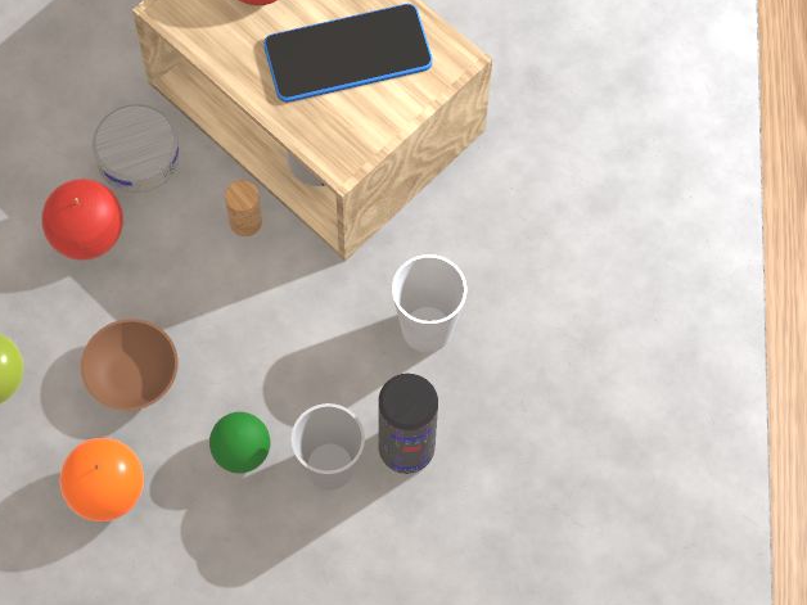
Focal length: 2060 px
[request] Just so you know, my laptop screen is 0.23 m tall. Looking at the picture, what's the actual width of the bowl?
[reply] 0.09 m.
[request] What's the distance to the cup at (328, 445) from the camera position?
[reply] 1.94 m.
